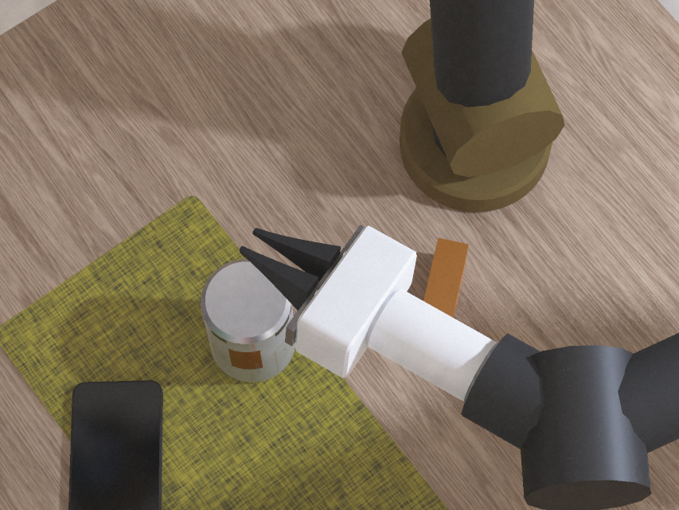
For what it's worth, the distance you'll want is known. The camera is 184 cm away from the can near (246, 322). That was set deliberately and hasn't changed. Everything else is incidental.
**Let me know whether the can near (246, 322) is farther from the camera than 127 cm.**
yes

